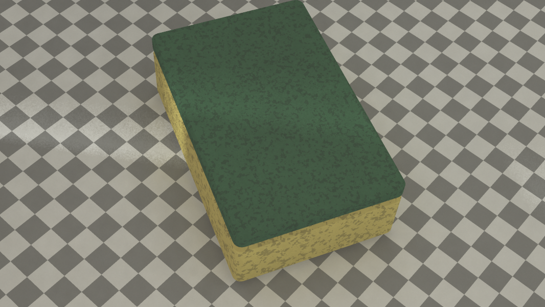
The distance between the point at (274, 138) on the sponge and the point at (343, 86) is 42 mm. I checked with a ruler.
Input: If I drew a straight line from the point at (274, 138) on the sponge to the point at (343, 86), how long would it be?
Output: 42 mm.
